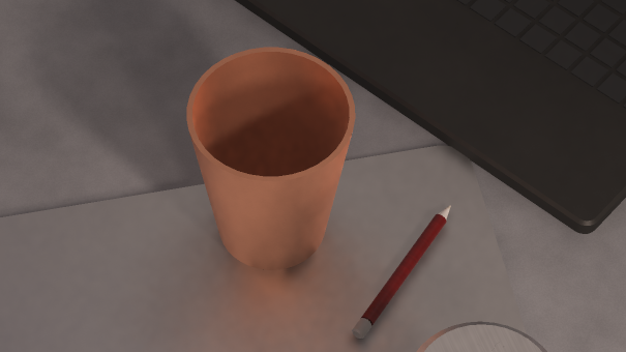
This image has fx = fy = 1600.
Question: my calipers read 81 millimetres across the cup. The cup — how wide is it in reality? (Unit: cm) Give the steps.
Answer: Physical span: about 8.1 cm, as given
There's nothing to calculate: the width is 8.1 cm.
